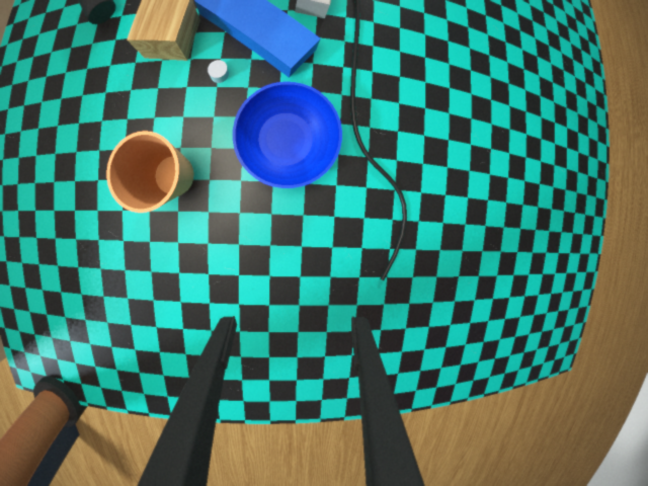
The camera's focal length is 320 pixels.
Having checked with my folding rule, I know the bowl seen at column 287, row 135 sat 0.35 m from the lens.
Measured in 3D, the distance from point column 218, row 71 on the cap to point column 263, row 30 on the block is 0.068 m.
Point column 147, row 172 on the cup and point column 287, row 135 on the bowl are 0.163 m apart.
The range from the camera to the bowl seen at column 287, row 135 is 0.35 m.
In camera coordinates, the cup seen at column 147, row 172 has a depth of 0.309 m.
